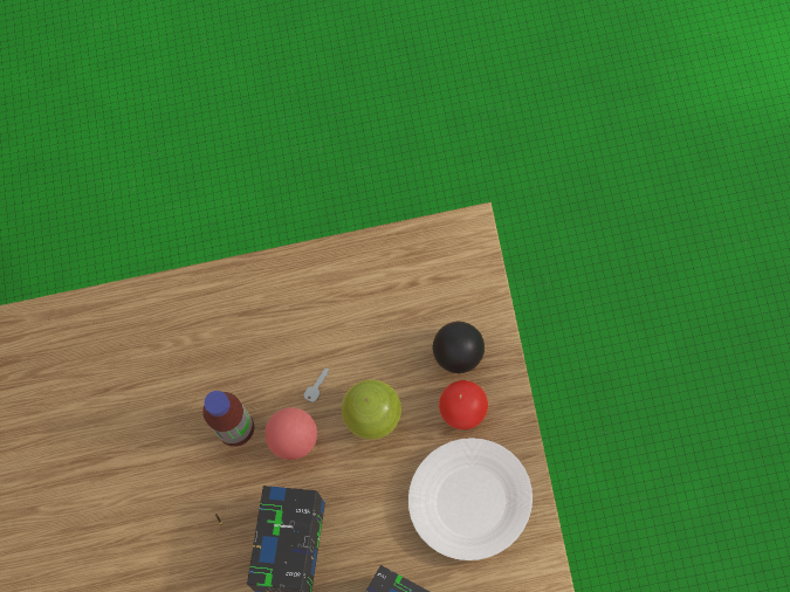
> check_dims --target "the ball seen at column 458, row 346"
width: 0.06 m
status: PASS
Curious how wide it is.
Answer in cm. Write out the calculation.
Actual size ≈ 6.0 cm, as given
No estimate is needed, so the answer is 6.0 cm.
